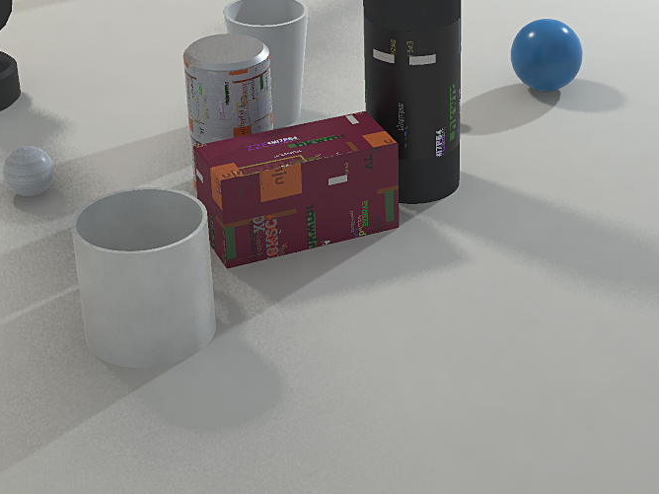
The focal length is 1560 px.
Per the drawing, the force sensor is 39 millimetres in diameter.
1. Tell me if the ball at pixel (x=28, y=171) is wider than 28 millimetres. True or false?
True
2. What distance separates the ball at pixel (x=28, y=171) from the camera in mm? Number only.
1219
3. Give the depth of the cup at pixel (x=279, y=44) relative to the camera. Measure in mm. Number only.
1316
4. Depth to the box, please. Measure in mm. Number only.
1153
